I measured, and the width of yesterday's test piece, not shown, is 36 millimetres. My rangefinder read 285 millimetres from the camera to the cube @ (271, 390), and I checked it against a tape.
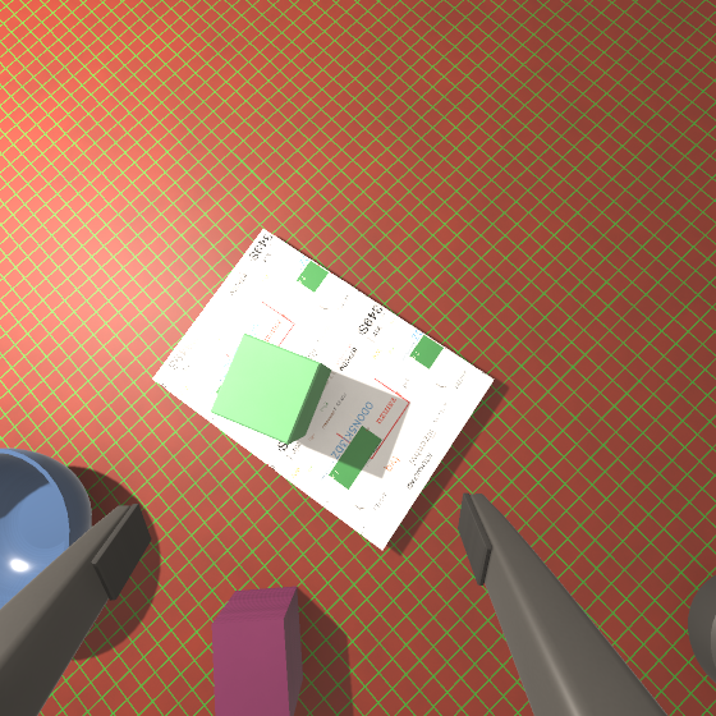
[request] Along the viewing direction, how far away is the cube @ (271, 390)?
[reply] 285 millimetres
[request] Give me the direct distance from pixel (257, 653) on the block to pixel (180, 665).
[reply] 121 millimetres
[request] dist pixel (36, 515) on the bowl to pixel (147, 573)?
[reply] 139 millimetres
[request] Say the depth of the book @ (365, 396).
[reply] 353 millimetres
